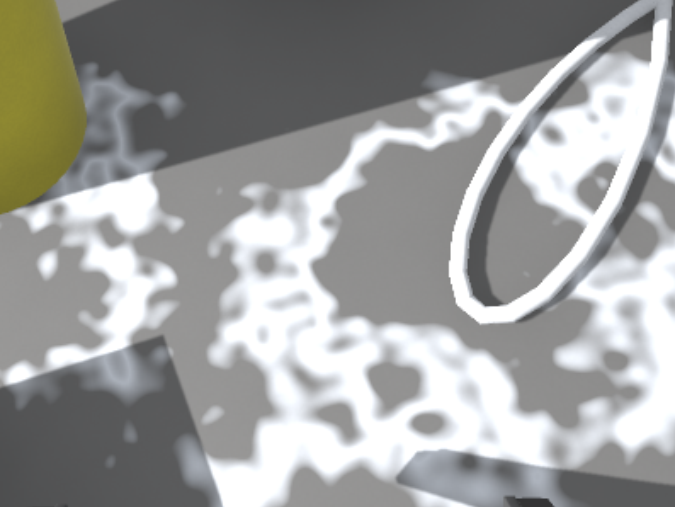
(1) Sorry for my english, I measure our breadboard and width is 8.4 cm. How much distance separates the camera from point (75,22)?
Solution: Approx. 22.1 cm
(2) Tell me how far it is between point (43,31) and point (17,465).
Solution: Approx. 8.8 cm
